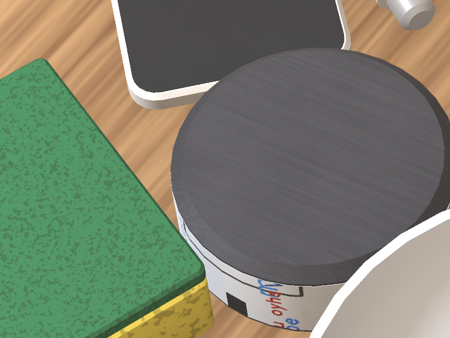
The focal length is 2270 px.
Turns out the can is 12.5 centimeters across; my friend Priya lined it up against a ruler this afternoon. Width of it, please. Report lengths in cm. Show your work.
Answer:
Actual size = 12.5 cm (given)
Answer: 12.5 cm
